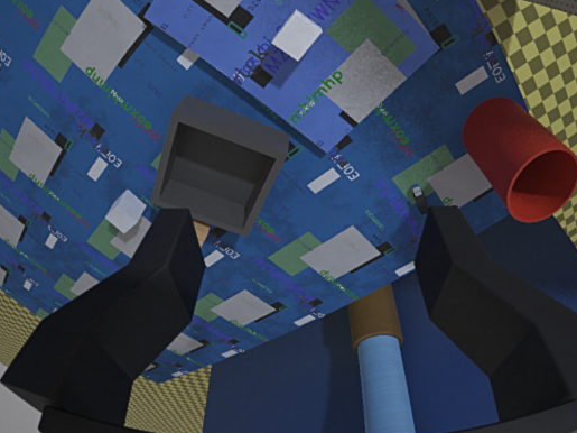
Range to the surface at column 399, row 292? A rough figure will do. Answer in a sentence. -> The surface at column 399, row 292 has a depth from the camera of 66 centimeters.
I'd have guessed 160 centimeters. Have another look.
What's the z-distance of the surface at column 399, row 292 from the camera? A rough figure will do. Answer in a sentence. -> The surface at column 399, row 292 has a depth from the camera of 66 centimeters.
